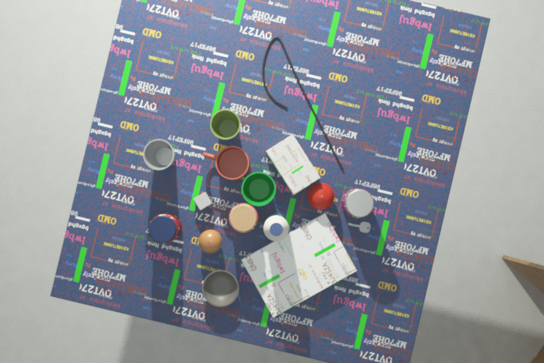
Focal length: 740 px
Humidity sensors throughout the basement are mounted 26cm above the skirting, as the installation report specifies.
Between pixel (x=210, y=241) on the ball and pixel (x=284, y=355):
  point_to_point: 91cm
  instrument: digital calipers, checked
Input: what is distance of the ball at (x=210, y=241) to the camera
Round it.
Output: 140cm
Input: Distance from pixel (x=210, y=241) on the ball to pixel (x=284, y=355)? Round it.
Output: 91cm
